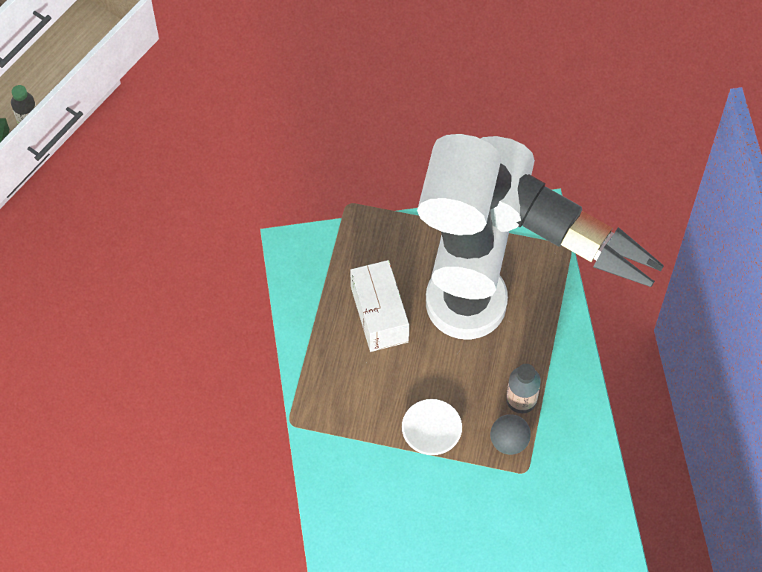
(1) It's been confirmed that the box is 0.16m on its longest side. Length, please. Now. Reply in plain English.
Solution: The overall length of the box works out to 0.16m.
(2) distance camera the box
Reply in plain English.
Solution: The box is at a depth of 3.33m.
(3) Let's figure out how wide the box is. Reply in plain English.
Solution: Width-wise, the box comes in at 0.08m.
